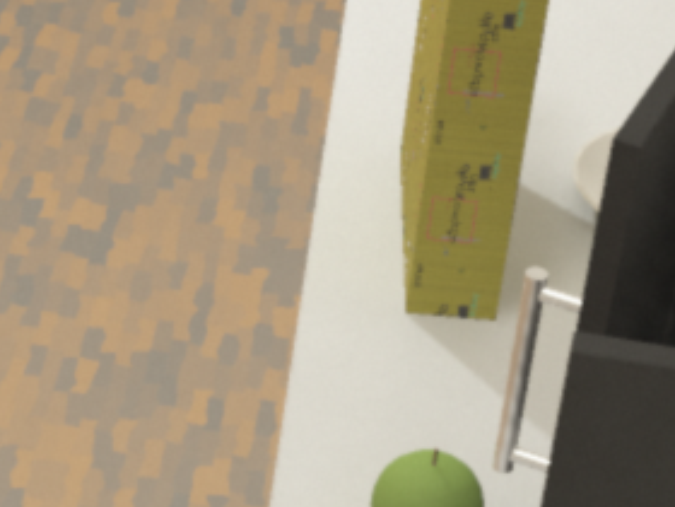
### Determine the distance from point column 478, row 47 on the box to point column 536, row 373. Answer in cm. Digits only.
20.3

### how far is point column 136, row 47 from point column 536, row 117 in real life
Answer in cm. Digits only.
192.6

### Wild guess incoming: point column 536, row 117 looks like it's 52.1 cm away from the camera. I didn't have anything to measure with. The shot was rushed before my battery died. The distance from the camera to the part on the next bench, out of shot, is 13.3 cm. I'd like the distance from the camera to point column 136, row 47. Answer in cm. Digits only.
359.3

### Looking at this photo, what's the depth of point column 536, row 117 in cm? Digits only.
172.6

